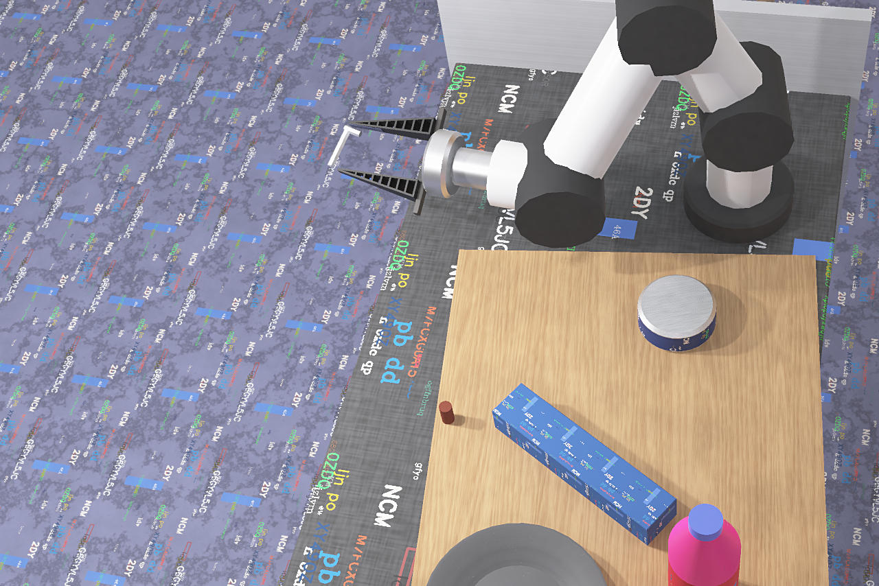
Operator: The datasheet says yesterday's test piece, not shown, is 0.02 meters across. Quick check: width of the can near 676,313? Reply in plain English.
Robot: Looks like 0.08 meters.
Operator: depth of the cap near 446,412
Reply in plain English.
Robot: Estimated at 1.48 meters.
